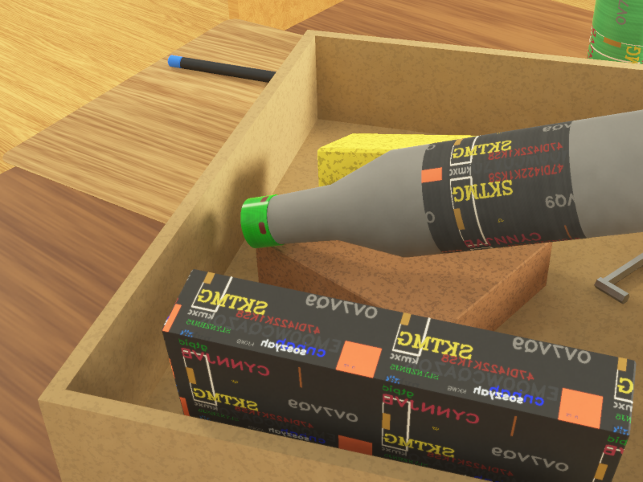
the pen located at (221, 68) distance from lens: 82.4 cm
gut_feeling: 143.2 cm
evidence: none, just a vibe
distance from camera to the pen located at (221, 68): 82.4 cm
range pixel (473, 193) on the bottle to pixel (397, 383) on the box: 14 cm
